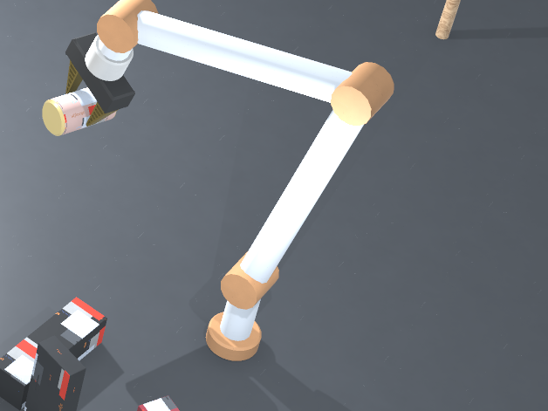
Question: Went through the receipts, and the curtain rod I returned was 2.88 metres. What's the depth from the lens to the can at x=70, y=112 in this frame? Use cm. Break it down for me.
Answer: Physical size ≈ 9.5 cm
Opposite edges: (44, 120), (95, 104)
Size in pixels = sqrt((95 - 44)^2 + (120 - 104)^2) = 53 px
Focal length ≈ 2560 px
Distance from the camera = focal length * physical size / size in pixels = 2560 * 9.5 / 53 = 458.9 cm
